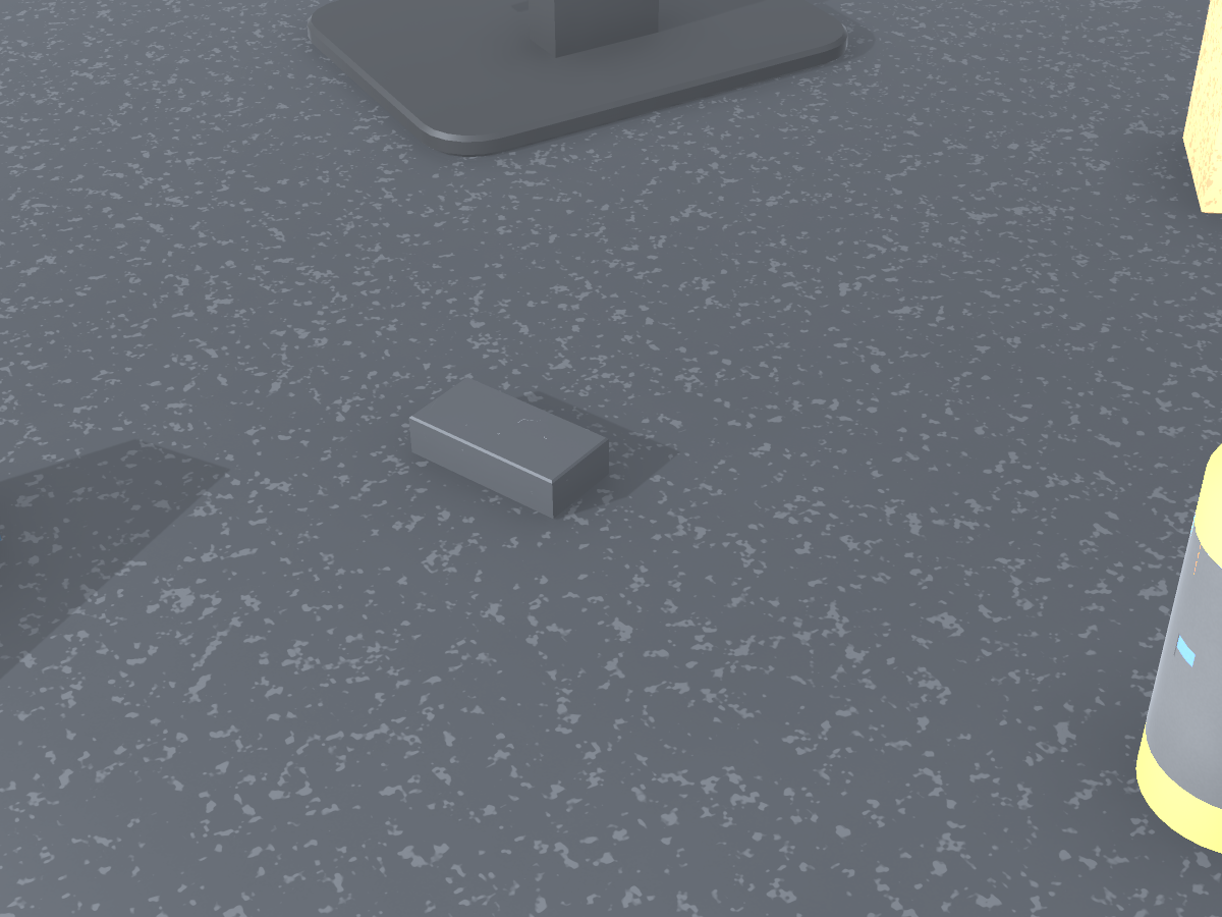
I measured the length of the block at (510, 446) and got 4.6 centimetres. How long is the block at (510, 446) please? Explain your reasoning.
True size ≈ 4.6 cm (from the question)
No estimate is needed, so the answer is 4.6 cm.
